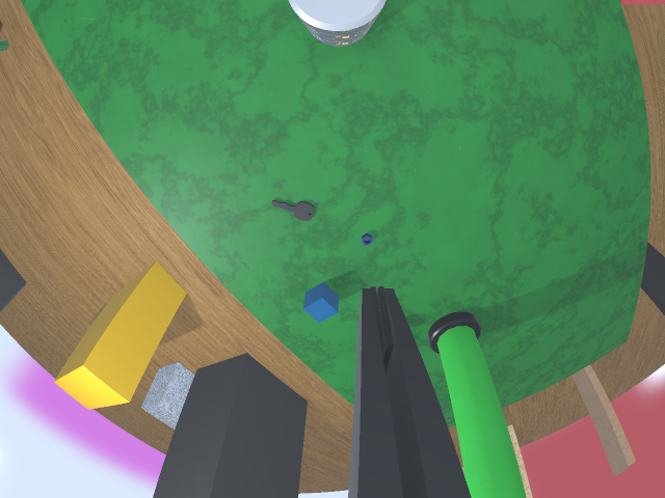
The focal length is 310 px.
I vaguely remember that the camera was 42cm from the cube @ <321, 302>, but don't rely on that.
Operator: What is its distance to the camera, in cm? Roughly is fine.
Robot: Estimated at 40cm.
